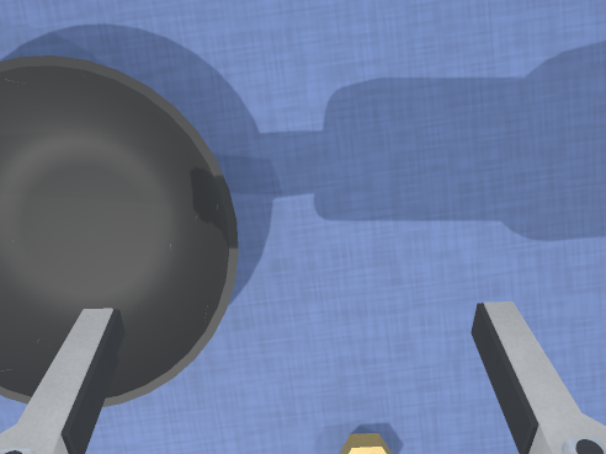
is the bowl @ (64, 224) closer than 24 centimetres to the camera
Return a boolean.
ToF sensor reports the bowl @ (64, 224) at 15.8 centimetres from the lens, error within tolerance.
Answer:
true
